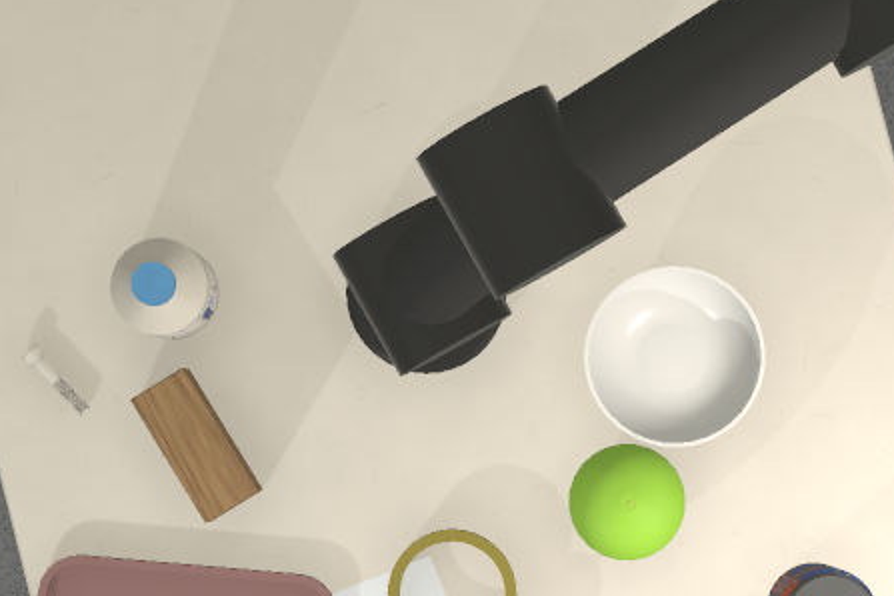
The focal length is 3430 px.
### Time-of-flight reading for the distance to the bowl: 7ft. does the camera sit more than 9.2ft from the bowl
no

